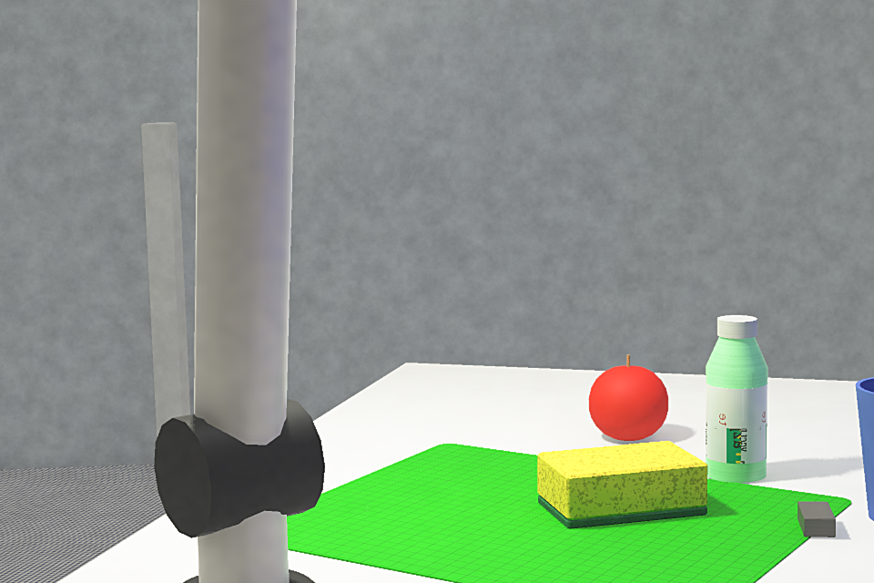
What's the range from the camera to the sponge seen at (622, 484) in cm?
Maybe 109 cm.

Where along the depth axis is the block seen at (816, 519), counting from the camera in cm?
106 cm, roughly.

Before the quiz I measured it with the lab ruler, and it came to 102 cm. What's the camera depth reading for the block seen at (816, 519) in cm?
Using the given value, 102 cm.

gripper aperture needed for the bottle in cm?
4 cm

